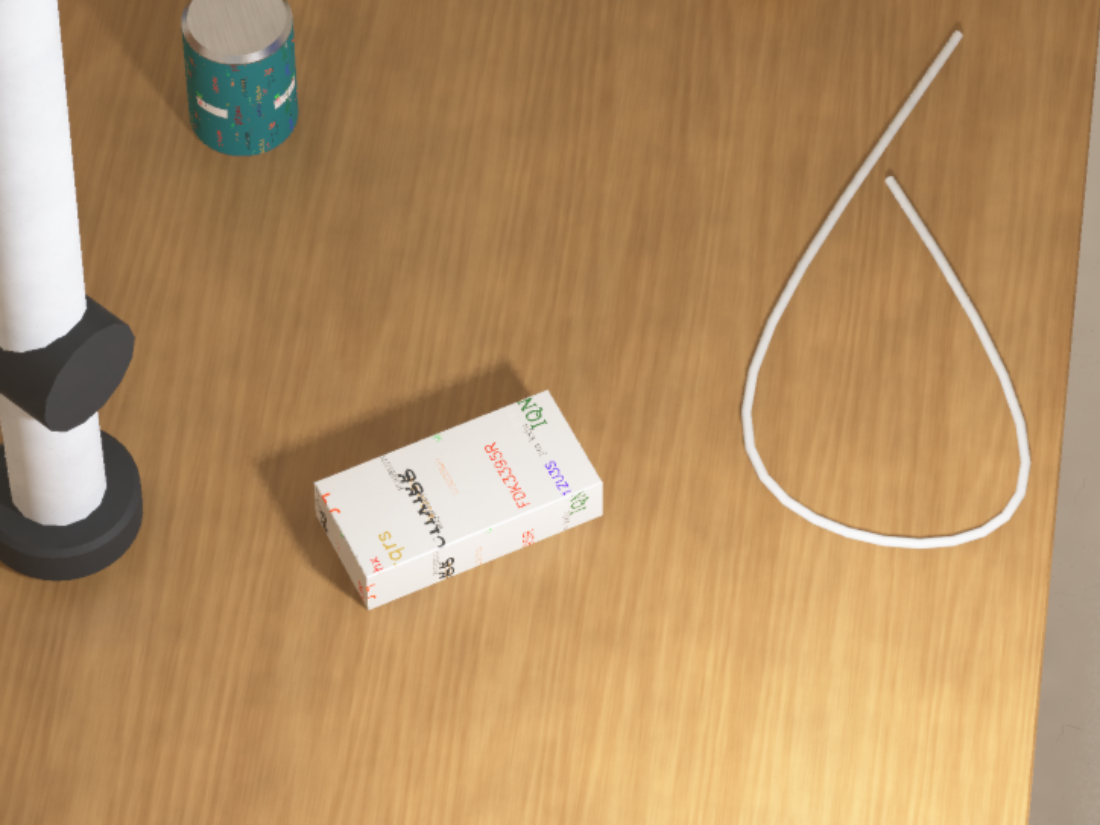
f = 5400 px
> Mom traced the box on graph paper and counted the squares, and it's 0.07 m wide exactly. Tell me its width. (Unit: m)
0.07 m.
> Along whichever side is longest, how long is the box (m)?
0.14 m.
